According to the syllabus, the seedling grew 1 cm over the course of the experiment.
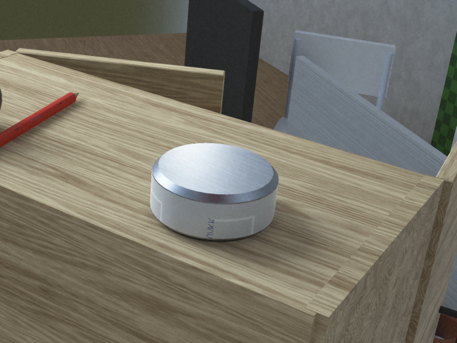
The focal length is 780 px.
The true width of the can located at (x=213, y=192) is 8.2 cm.
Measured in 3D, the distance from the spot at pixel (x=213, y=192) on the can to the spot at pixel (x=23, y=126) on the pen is 20.9 cm.
